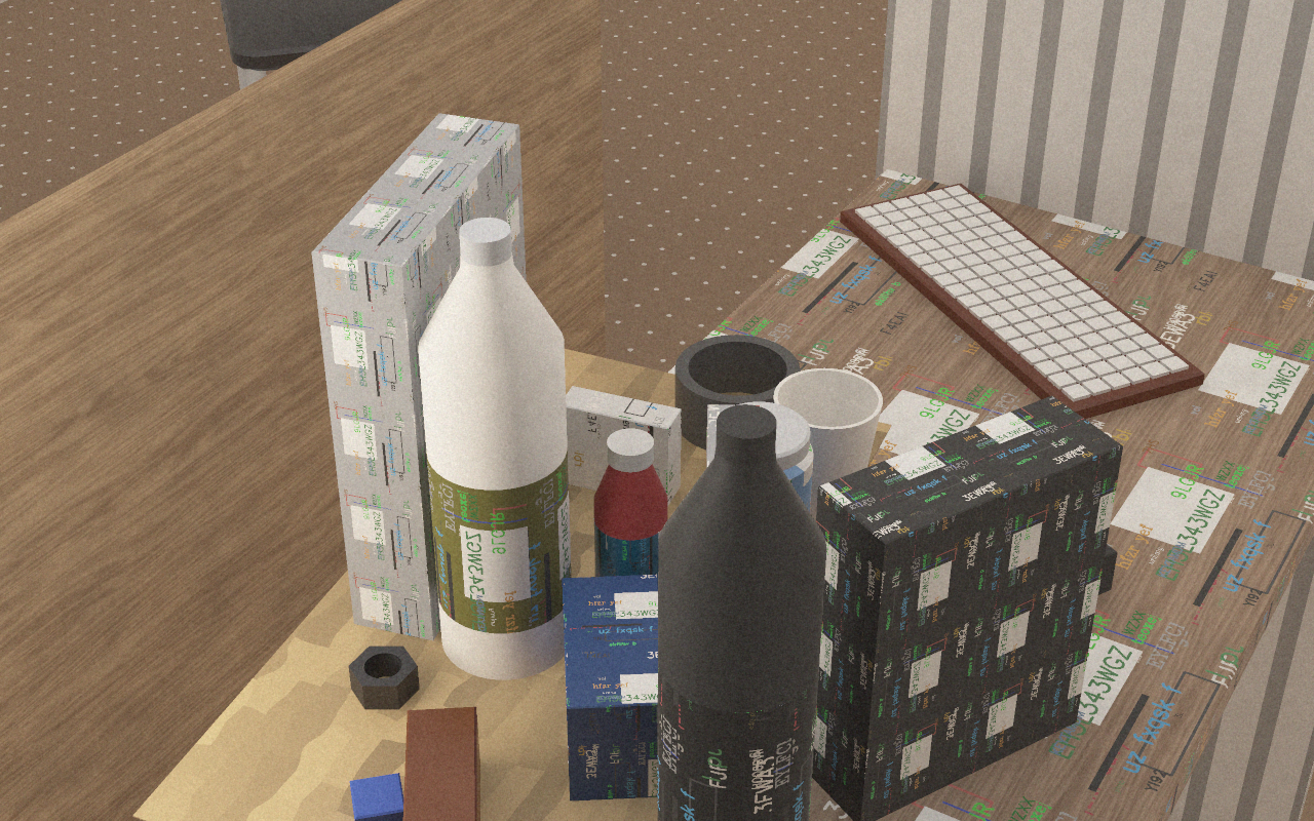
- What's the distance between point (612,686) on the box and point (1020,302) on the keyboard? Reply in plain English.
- Somewhere around 63.7 cm.
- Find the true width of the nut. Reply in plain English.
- It's about 4.3 cm across.
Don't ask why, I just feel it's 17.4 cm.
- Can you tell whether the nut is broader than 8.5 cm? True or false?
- False
